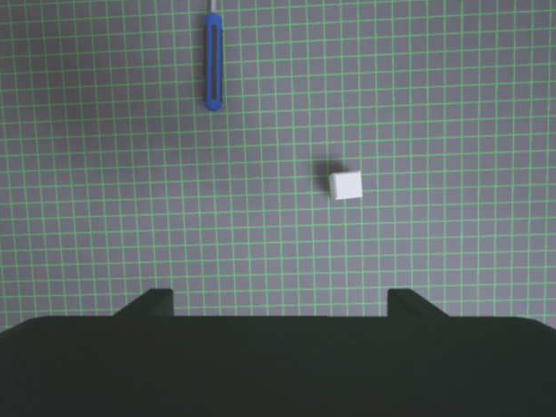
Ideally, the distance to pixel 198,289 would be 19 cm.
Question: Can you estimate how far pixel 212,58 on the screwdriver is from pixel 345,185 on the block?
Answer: 12.3 cm

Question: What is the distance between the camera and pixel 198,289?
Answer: 19.4 cm

